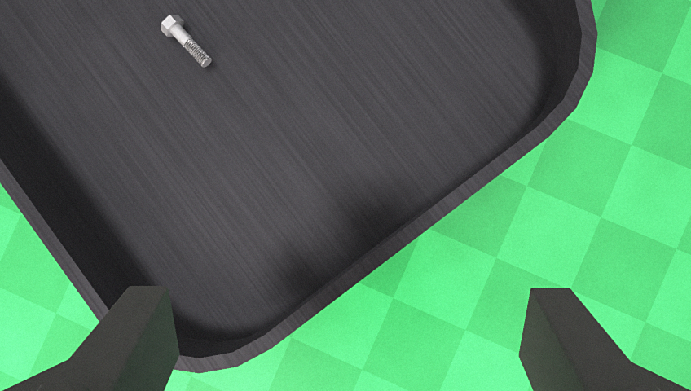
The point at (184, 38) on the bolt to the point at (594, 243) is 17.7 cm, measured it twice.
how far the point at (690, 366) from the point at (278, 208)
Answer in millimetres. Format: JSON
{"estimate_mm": 168}
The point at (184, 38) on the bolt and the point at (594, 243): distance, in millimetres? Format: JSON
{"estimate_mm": 177}
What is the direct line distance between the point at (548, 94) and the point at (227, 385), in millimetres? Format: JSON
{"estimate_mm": 169}
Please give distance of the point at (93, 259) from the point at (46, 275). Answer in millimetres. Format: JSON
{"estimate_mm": 31}
